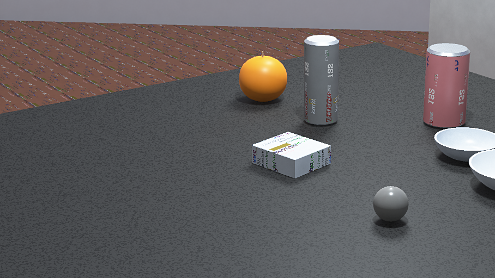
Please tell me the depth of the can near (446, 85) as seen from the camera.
That's 55.1 in.

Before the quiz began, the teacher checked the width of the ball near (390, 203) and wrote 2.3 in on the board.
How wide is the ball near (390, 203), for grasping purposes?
2.3 in wide.

